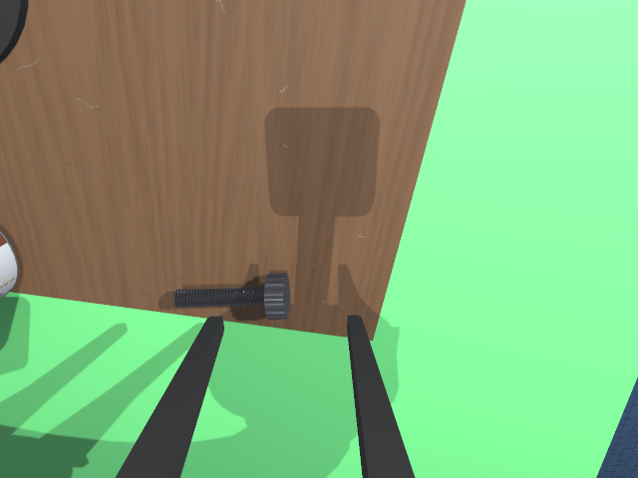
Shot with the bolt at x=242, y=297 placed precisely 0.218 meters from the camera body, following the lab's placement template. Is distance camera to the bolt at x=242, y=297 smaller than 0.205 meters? Nope
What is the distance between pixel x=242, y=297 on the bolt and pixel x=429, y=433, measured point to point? 0.205 meters
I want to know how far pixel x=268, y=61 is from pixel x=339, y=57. 0.035 meters
